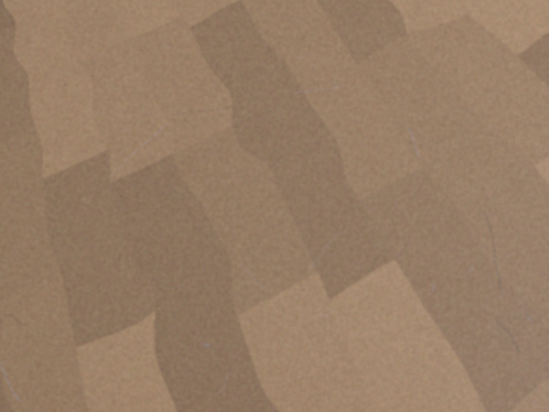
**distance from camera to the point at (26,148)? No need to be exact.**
about 29cm

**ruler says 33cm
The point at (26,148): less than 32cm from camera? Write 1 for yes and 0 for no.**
0

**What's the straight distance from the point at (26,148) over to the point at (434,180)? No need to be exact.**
about 17cm

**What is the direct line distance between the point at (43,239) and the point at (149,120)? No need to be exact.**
about 6cm

